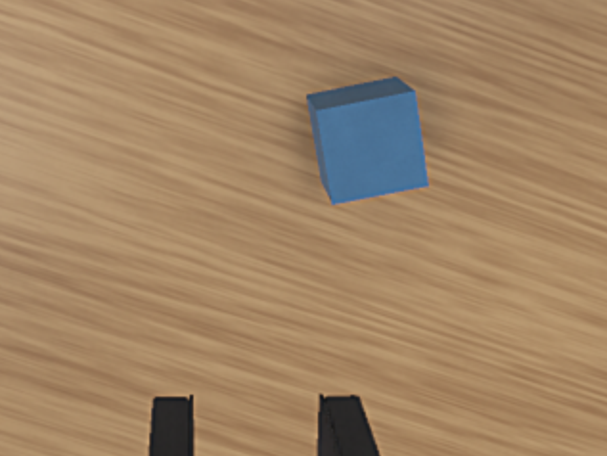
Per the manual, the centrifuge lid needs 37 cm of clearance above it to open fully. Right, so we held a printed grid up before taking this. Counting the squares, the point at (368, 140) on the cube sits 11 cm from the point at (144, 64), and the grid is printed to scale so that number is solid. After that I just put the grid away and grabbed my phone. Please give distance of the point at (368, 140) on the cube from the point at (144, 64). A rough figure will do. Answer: Using the given value, 11 cm.
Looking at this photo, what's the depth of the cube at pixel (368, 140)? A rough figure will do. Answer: Depth: 43 cm.
